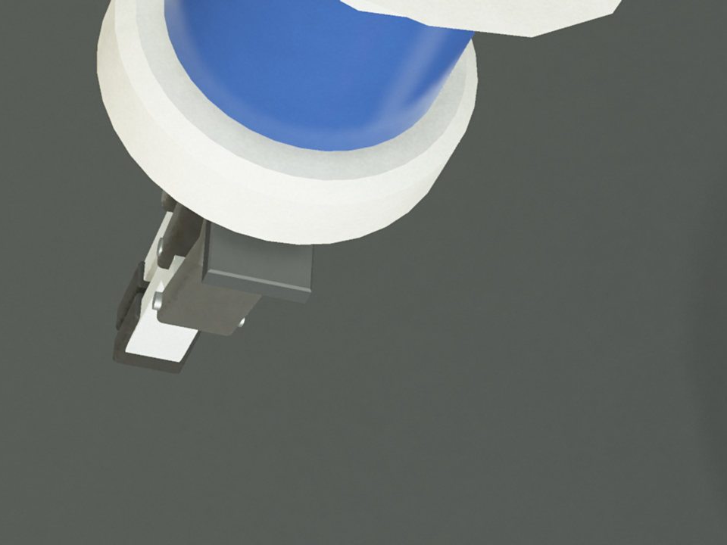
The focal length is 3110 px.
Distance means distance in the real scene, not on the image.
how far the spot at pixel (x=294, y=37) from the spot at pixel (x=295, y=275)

0.067 meters

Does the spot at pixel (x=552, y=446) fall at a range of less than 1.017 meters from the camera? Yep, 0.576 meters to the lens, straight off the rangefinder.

Yes

